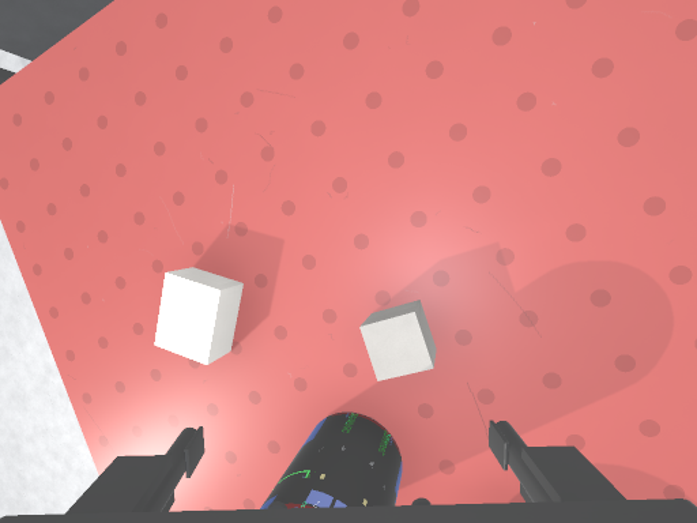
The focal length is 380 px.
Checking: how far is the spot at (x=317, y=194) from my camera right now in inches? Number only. 11
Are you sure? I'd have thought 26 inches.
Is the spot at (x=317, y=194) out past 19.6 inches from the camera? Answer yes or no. No.
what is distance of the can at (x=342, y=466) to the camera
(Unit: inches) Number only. 8.9
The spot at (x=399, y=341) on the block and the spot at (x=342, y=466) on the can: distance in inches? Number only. 3.2
